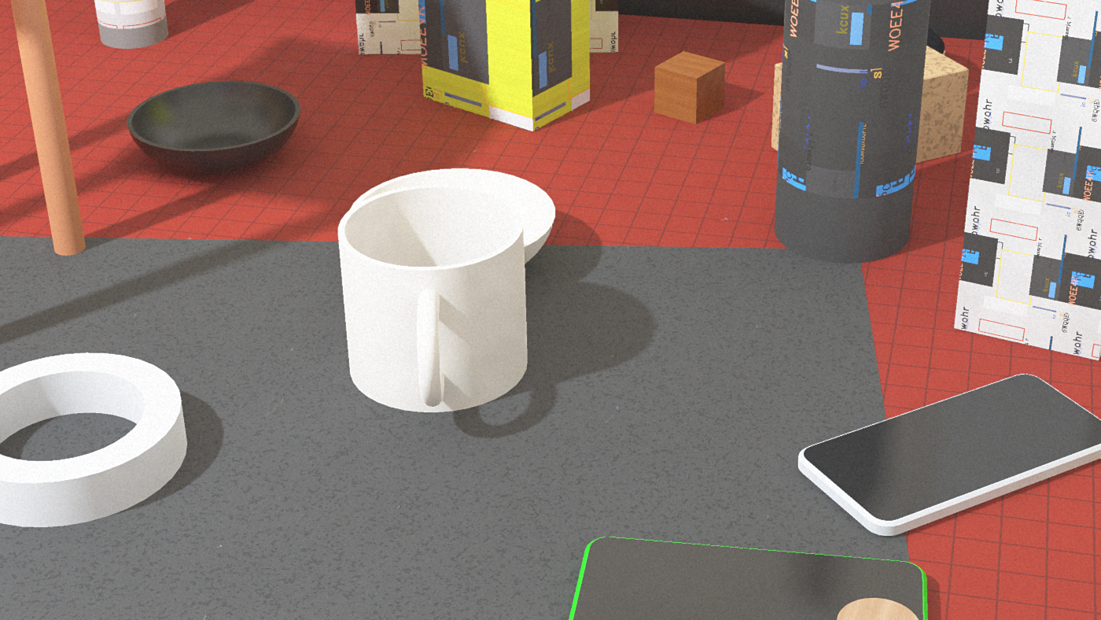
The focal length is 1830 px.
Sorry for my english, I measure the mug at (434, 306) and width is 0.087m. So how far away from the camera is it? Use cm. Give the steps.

Real size ≈ 8.7 cm, as given
Edges: (344, 301), (525, 295)
Size in the image = sqrt((525 - 344)^2 + (301 - 295)^2) = 181 px
Depth = focal length * real size / size in the image = 1830 * 8.7 / 181 = 88.0 cm
